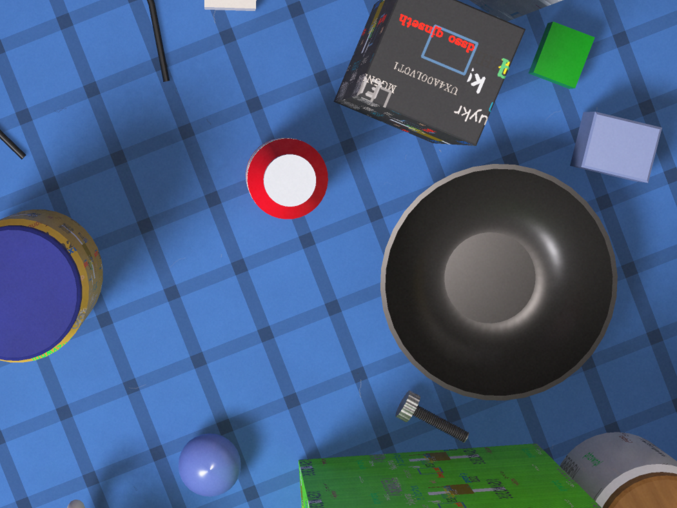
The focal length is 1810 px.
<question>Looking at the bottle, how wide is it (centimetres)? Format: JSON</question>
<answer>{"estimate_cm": 4.8}</answer>
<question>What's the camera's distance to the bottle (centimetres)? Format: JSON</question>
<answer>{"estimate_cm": 104.5}</answer>
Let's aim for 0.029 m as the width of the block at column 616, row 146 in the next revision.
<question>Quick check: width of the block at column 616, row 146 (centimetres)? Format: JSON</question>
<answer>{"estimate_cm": 4.9}</answer>
